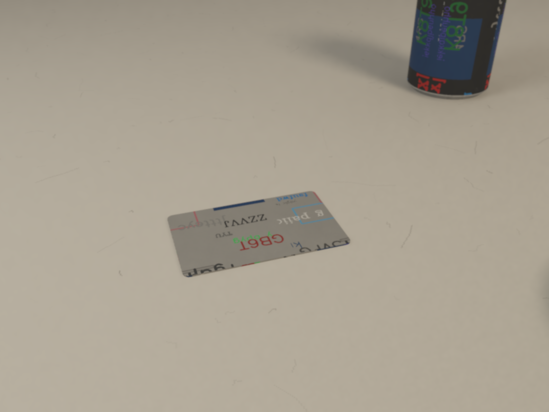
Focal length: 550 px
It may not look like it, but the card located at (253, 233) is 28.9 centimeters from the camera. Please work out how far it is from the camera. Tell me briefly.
28.9 centimeters from the camera.
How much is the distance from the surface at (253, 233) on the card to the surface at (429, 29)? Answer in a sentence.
It comes to 24.3 centimeters.
